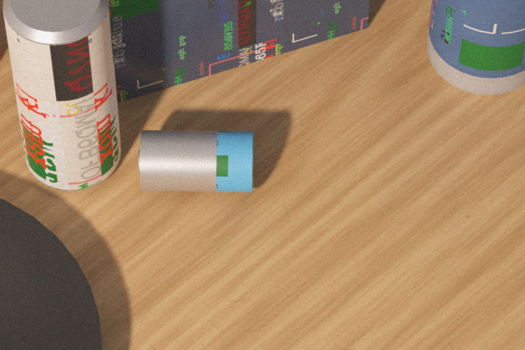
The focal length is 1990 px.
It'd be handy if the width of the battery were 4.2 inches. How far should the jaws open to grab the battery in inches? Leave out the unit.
1.3
